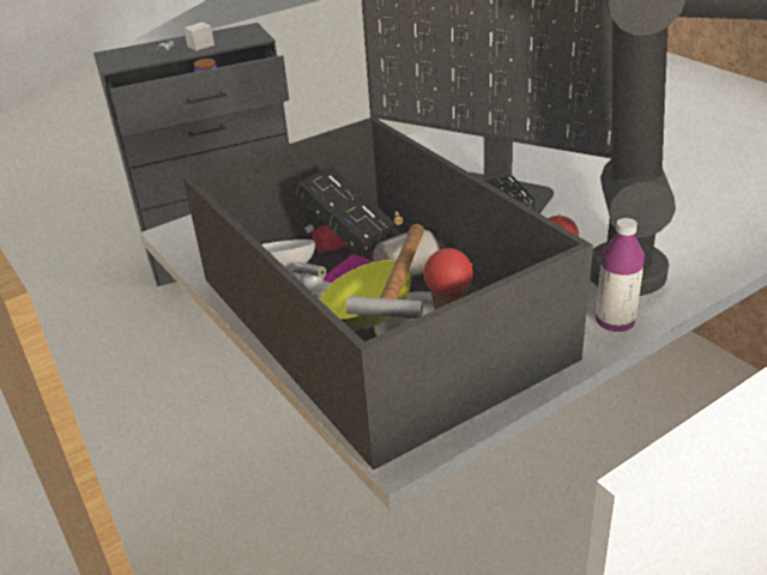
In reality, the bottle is 0.06 m wide.
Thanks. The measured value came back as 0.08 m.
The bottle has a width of 0.08 m.
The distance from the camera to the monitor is 2.12 m.
